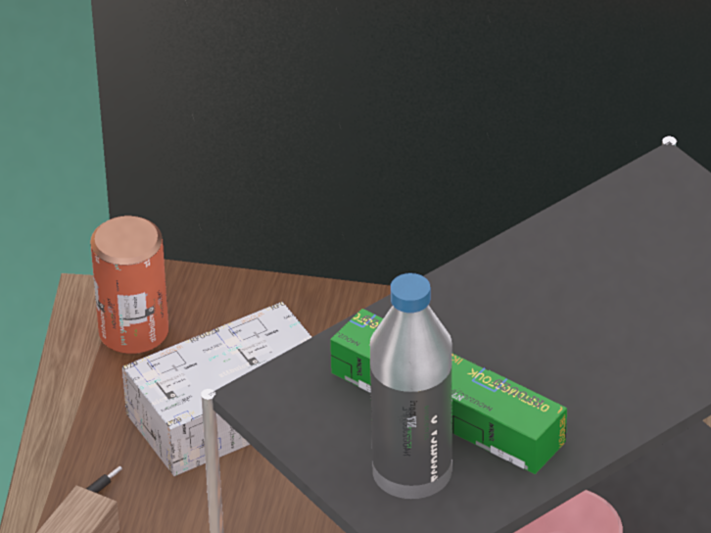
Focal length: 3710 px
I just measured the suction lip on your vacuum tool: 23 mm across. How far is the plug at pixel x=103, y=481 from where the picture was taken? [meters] The depth of the plug at pixel x=103, y=481 is 3.35 meters.
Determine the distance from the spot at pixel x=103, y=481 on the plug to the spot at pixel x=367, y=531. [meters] The 3D distance between the spot at pixel x=103, y=481 on the plug and the spot at pixel x=367, y=531 comes to 0.52 meters.
